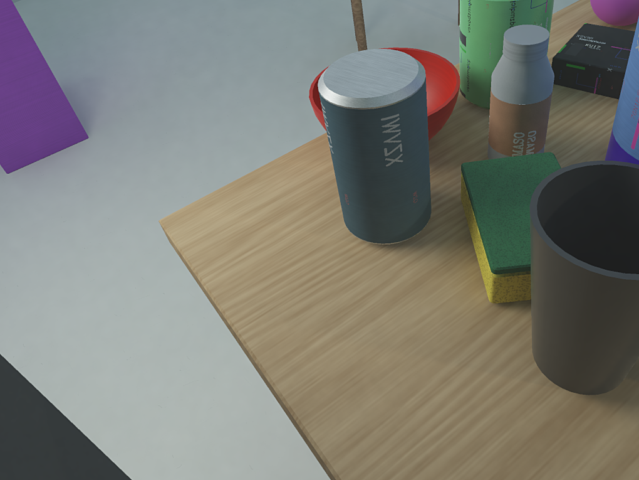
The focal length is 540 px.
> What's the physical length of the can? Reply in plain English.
About 13.1 centimetres, I think.
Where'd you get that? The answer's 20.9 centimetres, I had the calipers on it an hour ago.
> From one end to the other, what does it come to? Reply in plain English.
20.9 centimetres.
